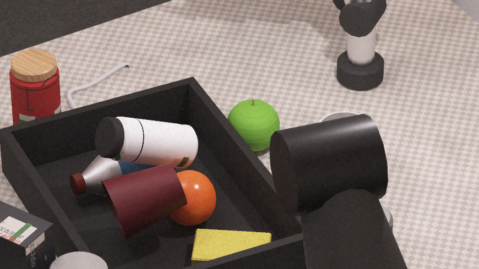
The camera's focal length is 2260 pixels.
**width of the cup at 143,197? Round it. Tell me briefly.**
Probably around 0.1 meters.

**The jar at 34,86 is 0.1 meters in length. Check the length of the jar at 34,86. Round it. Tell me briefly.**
0.1 meters end to end.

